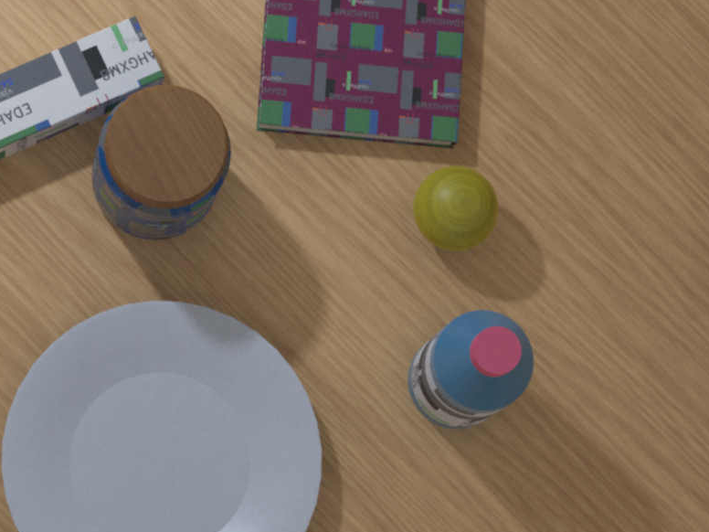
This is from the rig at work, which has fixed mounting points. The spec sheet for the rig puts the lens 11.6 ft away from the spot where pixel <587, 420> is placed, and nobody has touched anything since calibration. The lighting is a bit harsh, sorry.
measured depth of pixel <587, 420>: 11.6 ft
